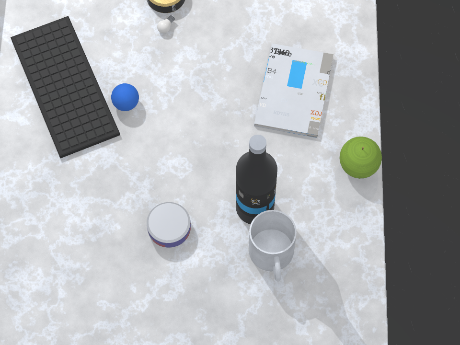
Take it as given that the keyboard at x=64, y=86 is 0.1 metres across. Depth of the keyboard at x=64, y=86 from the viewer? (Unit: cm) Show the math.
Physical size ≈ 10.0 cm (as stated)
Edges: (35, 98), (93, 74)
Size in pixels = √((93 − 35)² + (98 − 74)²) = 63 px
Focal length ≈ 1150 px
Depth = focal length × physical size ÷ size in pixels = 1150 × 10.0 ÷ 63 = 182.5 cm
